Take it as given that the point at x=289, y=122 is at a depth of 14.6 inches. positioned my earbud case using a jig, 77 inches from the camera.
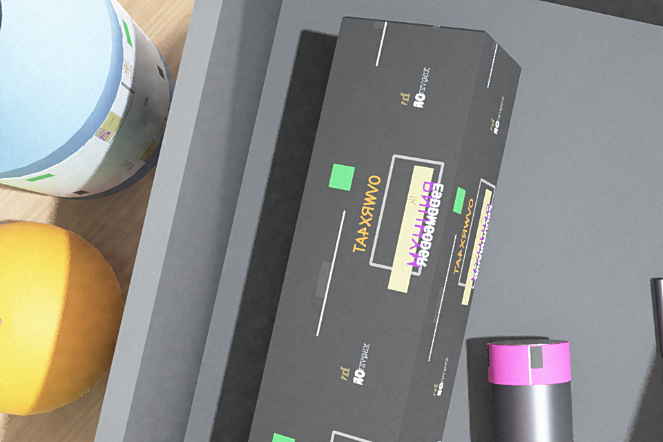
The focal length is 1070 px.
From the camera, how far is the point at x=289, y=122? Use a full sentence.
The camera sees the point at x=289, y=122 at a depth of 14.6 inches.
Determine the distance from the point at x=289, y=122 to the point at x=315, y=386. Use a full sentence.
Between the point at x=289, y=122 and the point at x=315, y=386, the distance is 3.8 inches.
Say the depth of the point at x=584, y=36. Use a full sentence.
The distance from the camera to the point at x=584, y=36 is 14.6 inches.
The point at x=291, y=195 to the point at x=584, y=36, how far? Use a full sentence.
Taking depth into account, the point at x=291, y=195 and the point at x=584, y=36 are 4.6 inches apart.
